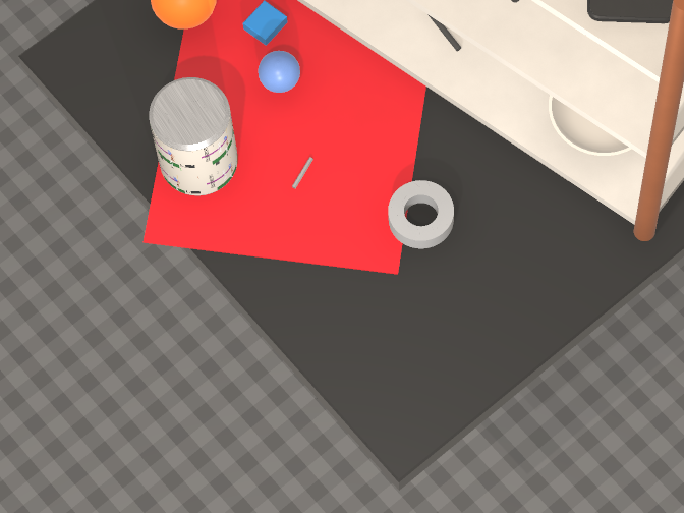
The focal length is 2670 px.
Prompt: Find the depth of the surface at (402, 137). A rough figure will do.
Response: 2.5 metres.

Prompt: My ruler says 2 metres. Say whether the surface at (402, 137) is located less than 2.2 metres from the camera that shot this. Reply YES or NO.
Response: YES.

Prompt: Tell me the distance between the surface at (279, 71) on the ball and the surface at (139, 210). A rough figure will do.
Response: 0.8 metres.

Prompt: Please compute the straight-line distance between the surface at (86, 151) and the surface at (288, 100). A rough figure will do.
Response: 0.8 metres.

